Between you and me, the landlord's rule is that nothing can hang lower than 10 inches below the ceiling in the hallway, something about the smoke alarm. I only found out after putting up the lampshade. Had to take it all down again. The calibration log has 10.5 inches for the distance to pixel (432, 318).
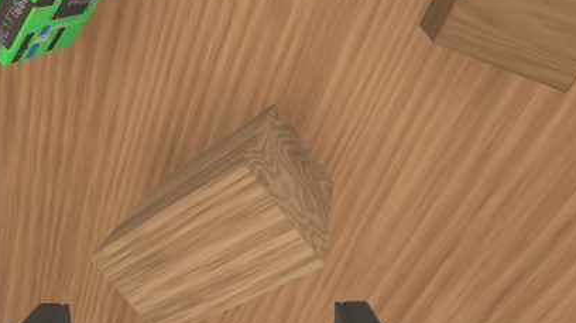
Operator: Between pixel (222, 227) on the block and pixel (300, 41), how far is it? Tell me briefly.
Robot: 3.8 inches
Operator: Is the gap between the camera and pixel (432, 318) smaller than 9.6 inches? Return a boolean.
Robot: False
